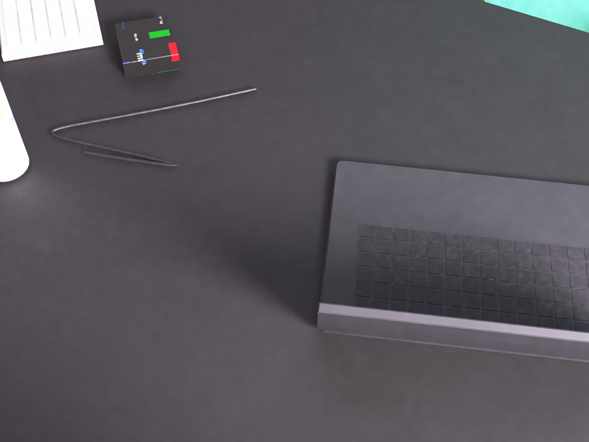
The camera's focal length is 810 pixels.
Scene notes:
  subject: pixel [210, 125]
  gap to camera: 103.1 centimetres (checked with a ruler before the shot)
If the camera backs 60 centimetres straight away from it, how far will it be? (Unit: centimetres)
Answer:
Going by the figure you gave, it's 163.1 centimetres.
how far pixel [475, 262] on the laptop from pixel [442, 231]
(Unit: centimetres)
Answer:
I get 5.3 centimetres.
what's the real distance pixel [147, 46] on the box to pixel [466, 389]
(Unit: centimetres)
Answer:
It comes to 60.4 centimetres.
